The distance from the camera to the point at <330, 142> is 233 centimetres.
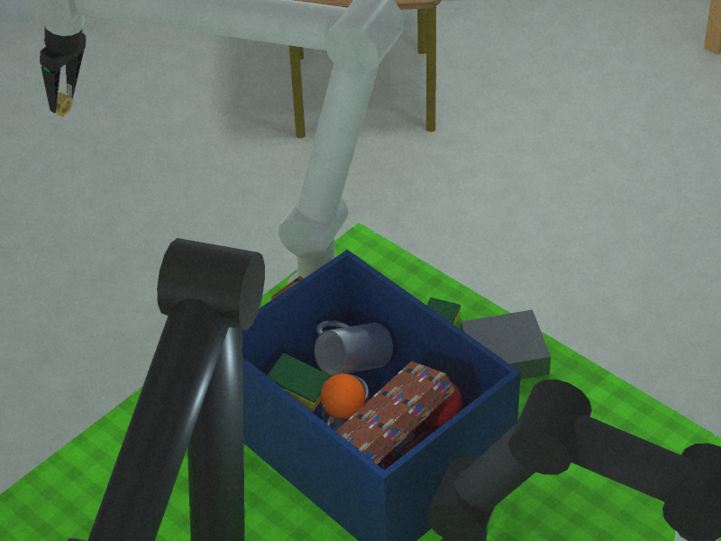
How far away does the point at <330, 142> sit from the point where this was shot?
233 centimetres
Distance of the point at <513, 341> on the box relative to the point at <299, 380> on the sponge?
about 39 centimetres
